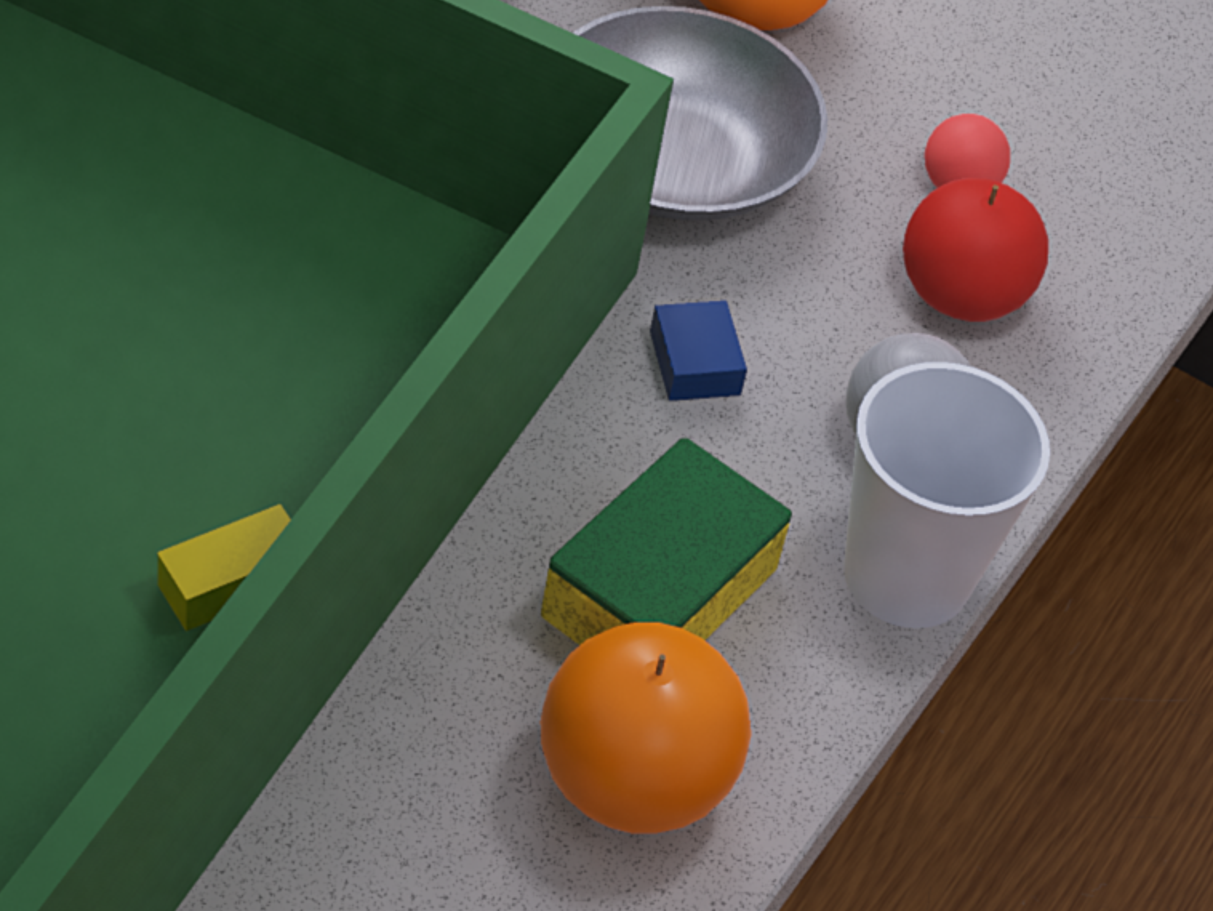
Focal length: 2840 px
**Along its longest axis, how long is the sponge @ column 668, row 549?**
~95 mm

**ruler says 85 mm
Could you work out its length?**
85 mm

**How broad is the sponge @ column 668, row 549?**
~57 mm

